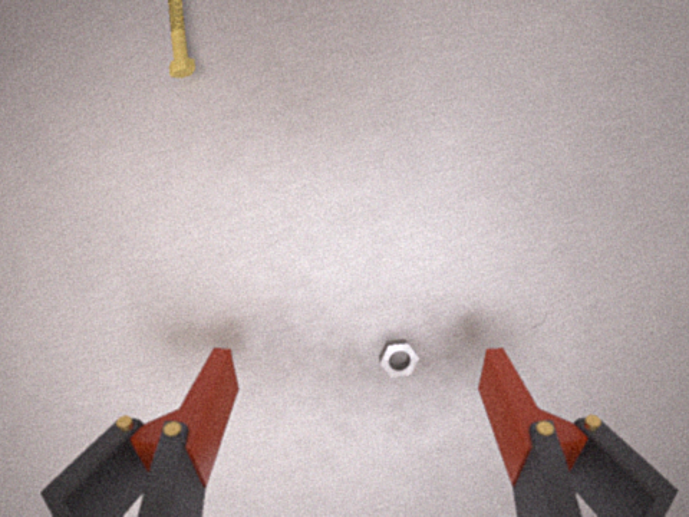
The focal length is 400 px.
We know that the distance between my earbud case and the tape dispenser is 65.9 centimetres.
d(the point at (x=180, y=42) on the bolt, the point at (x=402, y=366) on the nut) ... 15.3 centimetres
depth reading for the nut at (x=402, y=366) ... 15.2 centimetres
